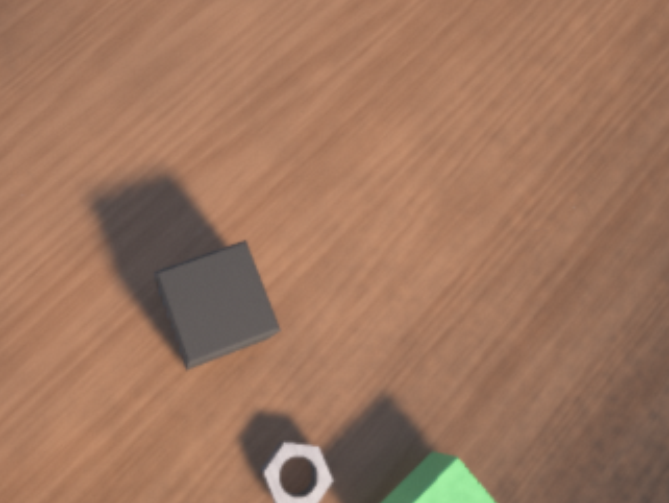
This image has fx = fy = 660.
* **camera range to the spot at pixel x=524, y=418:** 32.8 cm.
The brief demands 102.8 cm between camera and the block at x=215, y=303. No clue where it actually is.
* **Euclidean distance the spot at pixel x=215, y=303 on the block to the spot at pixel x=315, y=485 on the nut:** 9 cm.
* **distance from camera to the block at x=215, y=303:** 26.6 cm.
